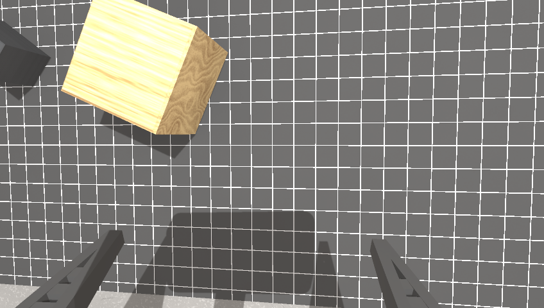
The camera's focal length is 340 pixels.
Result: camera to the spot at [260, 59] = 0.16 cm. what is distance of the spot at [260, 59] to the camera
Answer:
0.16 cm can't be right. It looks like about 19 cm.
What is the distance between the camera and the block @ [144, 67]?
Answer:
15 cm
